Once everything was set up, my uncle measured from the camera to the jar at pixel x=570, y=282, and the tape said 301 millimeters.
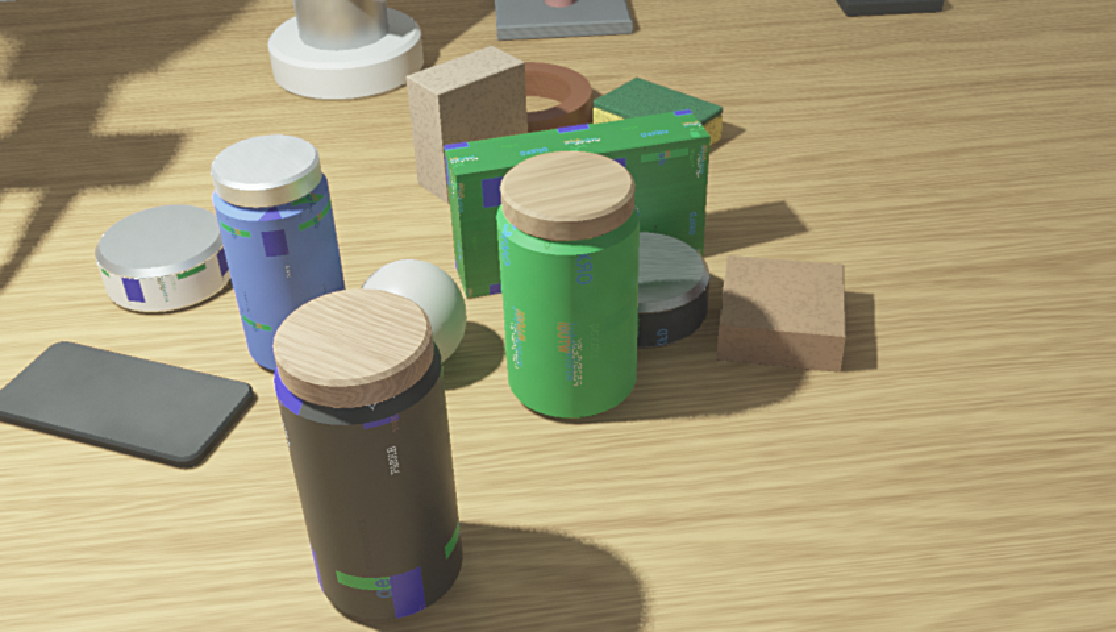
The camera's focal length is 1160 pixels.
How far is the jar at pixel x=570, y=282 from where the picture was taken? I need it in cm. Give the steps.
Distance = 30.1 cm, as given
There's nothing to calculate: the depth is 30.1 cm.
